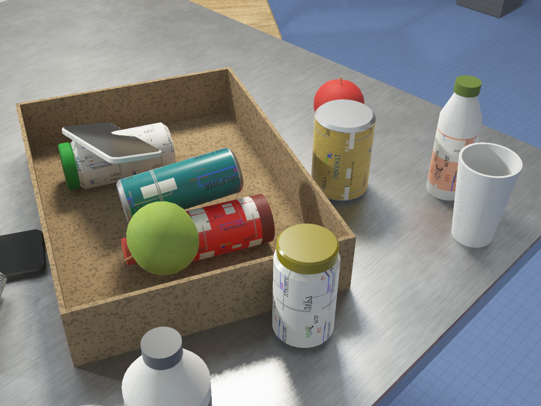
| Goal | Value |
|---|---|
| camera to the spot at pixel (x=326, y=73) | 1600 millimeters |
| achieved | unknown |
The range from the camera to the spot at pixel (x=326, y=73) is 1154 millimeters.
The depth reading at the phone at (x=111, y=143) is 842 millimeters.
